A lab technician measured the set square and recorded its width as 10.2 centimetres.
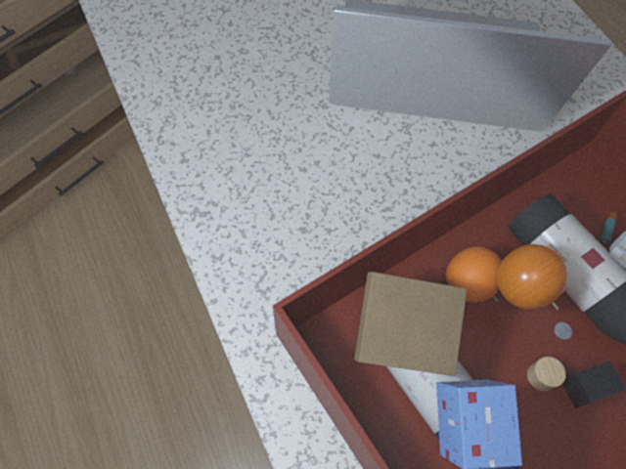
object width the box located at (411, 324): 11.9 centimetres
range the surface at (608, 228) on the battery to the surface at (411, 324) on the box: 38.7 centimetres
